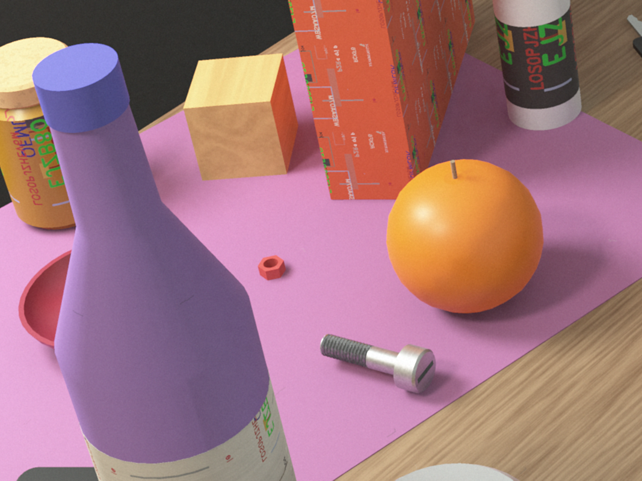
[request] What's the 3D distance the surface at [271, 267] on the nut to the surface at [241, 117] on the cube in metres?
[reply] 0.108 metres
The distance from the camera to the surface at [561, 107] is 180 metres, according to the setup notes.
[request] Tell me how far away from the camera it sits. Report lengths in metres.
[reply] I think there's been a mix-up: it looks like 1.068 metres, not 180 metres.
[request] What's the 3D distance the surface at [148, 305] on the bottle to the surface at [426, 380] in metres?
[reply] 0.285 metres
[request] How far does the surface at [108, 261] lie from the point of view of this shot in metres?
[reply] 0.647 metres
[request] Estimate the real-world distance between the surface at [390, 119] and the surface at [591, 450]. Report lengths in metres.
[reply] 0.242 metres
